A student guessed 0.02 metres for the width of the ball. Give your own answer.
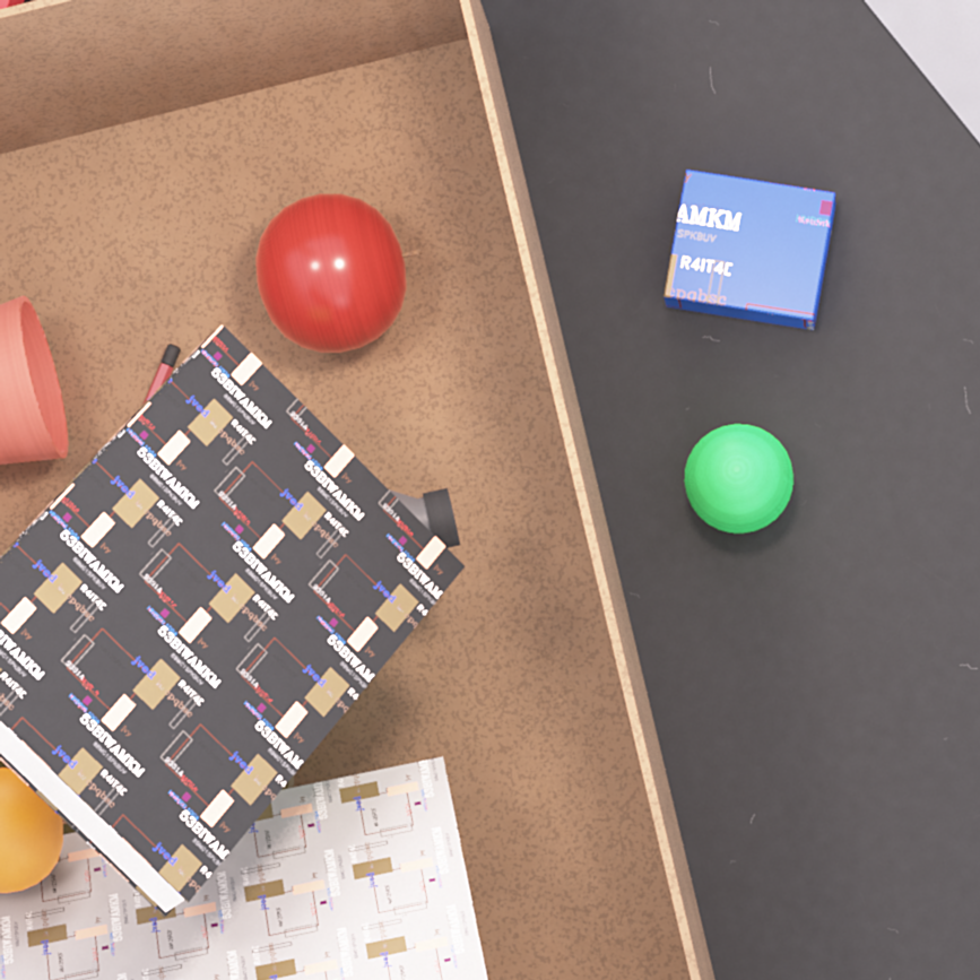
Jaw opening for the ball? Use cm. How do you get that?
Depth ≈ 204.8 cm
Endpoints: (685, 479), (791, 479)
Apparent size = 791 − 685 = 106 px
Focal length ≈ 3940 px
Real size = depth × apparent size ÷ focal length = 204.8 × 106 ÷ 3940 = 5.5 cm
